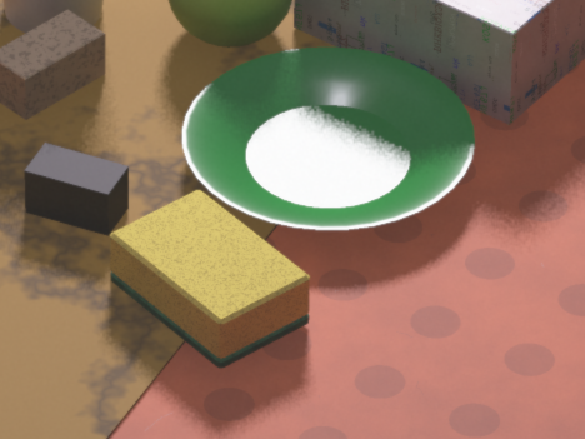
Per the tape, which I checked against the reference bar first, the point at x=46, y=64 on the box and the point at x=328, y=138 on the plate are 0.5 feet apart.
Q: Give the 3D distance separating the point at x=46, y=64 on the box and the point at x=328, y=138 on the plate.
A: 0.5 feet
